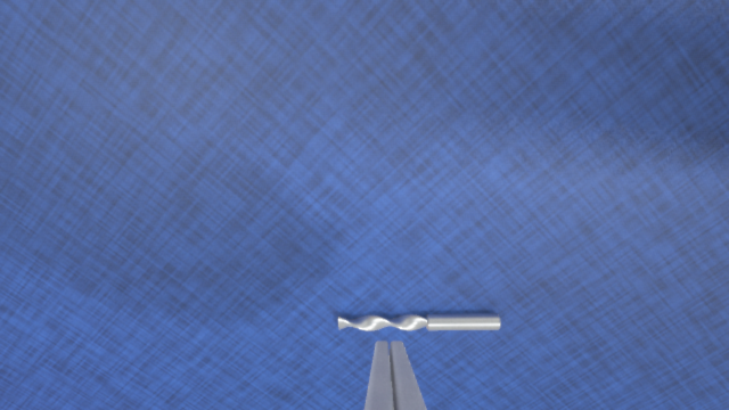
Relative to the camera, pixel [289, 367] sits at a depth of 21.1 cm.
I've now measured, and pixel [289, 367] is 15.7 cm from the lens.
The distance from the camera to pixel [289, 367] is 15.7 cm.
